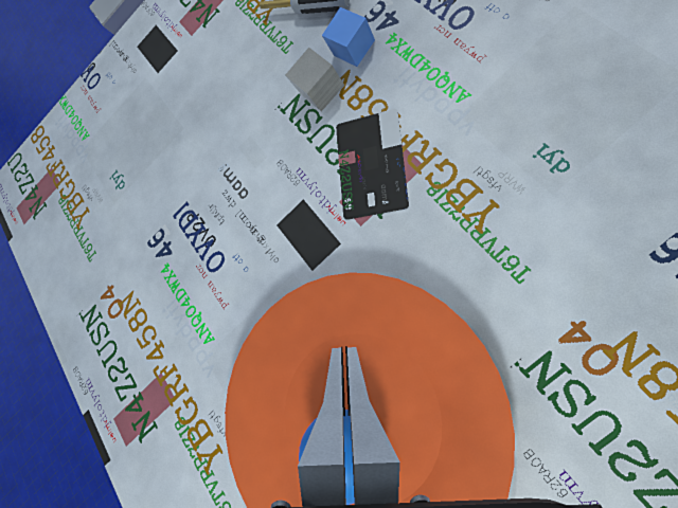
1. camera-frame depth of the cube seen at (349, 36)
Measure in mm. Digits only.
333
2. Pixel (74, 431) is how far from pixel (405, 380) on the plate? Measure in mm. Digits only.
1582
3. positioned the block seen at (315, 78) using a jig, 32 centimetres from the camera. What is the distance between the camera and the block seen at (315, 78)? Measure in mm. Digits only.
320
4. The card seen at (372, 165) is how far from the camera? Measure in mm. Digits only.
321
